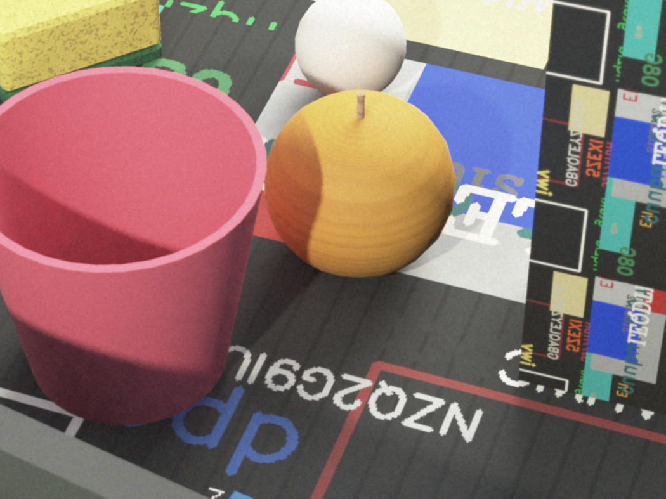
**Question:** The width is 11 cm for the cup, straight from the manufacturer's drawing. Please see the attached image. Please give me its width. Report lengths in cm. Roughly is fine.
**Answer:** 11 cm

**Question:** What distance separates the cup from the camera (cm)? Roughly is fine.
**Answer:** 97 cm.

